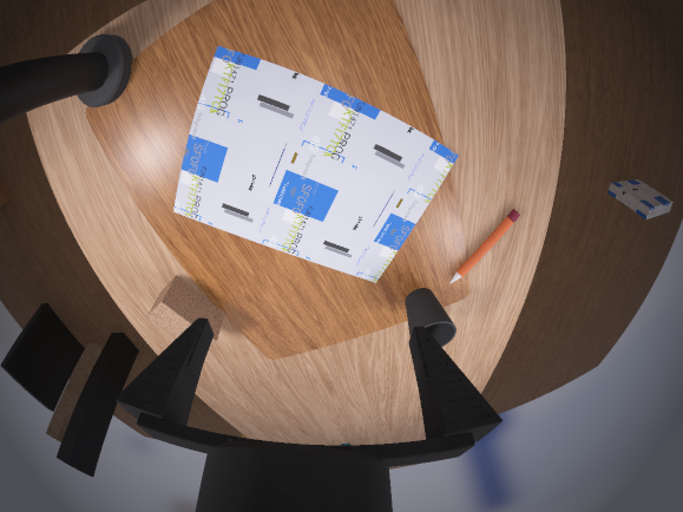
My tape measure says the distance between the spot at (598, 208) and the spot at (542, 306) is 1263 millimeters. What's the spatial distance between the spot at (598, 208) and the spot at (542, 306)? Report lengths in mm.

1263 millimeters

